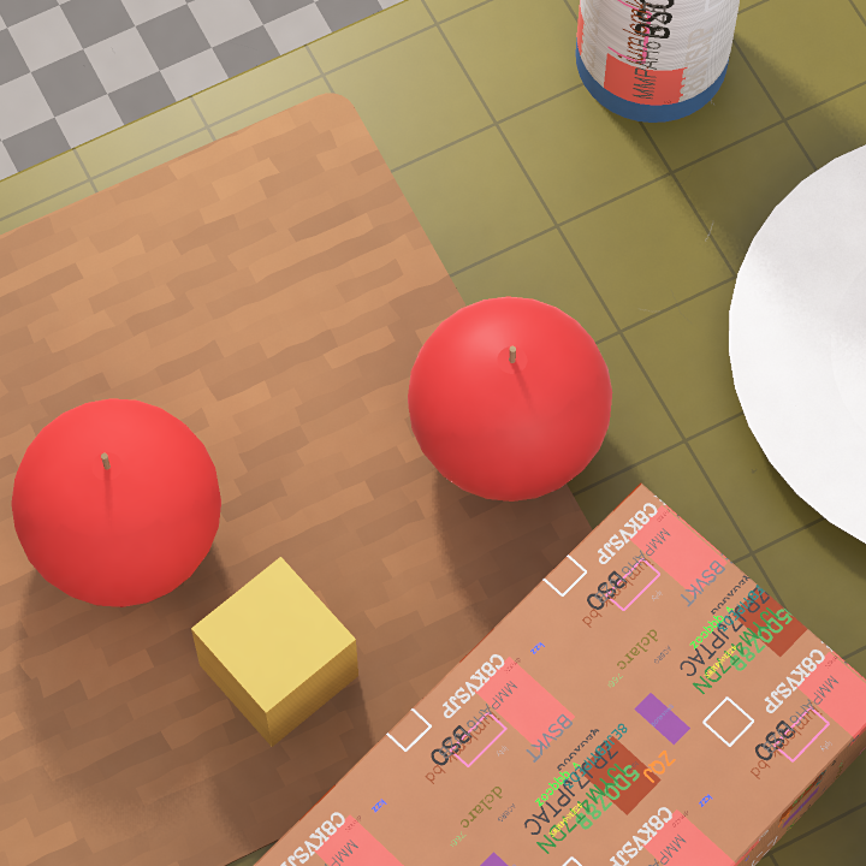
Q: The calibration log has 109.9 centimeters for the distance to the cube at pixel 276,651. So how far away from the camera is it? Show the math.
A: Distance from the camera = 109.9 cm (from the question)
There's nothing to calculate: the depth is 109.9 cm.
